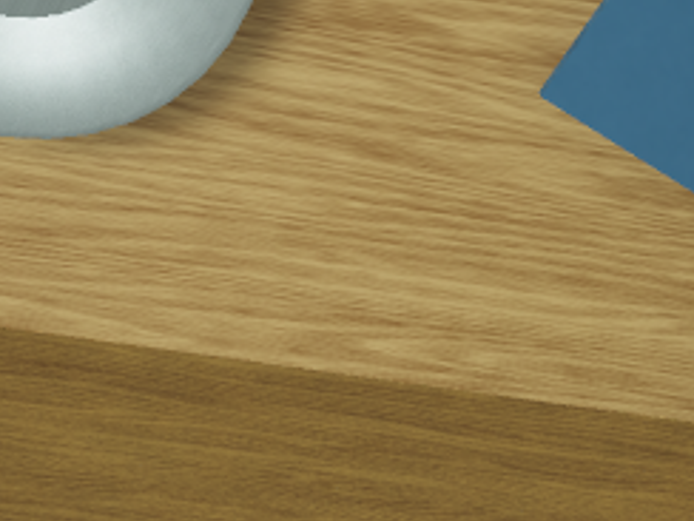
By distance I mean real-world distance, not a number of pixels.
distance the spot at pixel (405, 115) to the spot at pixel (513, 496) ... 43.1 inches
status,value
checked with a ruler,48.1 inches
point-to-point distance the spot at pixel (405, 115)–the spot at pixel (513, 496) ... 48.1 inches
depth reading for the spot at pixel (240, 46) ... 18.3 inches
